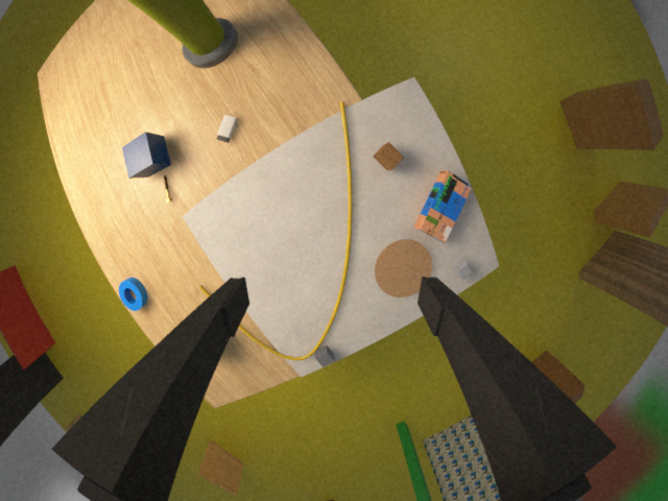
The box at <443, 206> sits 13.7 in from the camera.
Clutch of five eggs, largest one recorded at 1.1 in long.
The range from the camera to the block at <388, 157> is 12.7 in.
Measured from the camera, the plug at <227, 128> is 12.7 in away.
